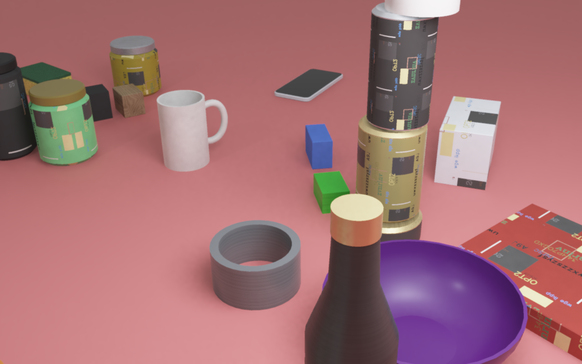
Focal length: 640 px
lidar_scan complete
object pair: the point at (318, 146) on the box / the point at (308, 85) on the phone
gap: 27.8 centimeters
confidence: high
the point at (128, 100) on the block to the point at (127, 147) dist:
10.7 centimeters
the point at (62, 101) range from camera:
75 centimeters
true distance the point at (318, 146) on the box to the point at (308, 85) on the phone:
27.8 centimeters
